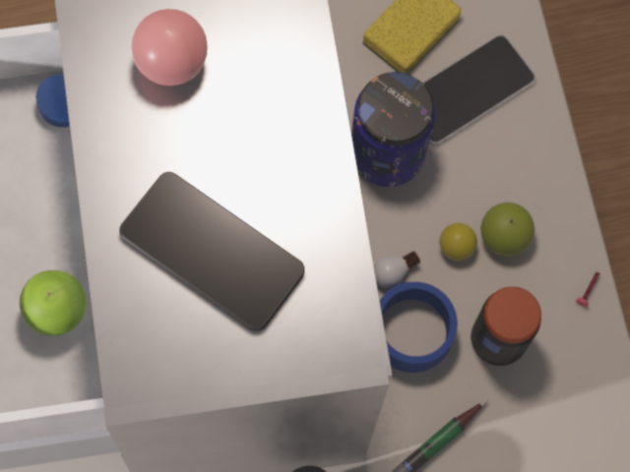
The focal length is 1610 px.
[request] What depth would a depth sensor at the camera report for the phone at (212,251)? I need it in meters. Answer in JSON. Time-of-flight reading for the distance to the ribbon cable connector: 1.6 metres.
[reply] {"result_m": 1.37}
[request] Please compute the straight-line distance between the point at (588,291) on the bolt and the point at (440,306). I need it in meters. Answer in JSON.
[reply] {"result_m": 0.17}
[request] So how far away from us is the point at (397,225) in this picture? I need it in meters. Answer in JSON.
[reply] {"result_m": 1.84}
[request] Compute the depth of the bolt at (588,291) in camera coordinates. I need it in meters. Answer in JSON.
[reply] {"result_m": 1.81}
